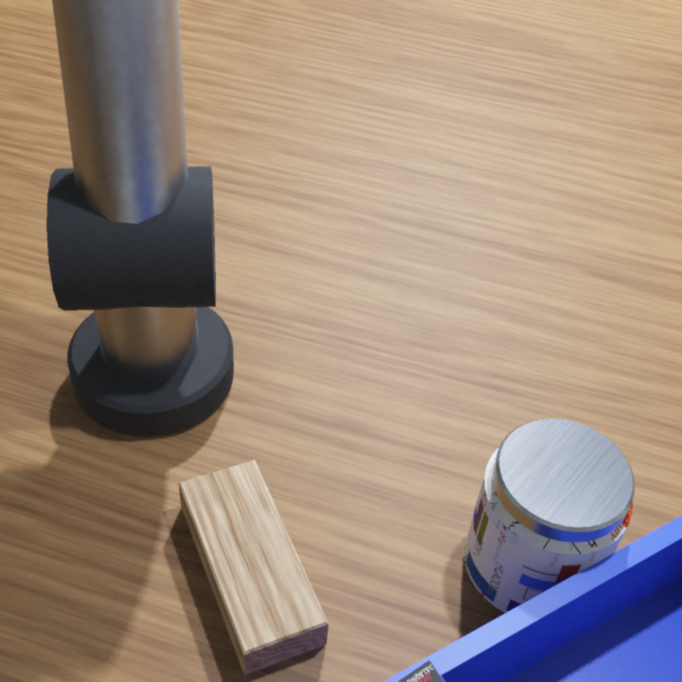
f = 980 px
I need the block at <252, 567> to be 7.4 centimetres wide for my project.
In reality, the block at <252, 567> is 5.7 centimetres wide.
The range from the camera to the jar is 55.8 centimetres.
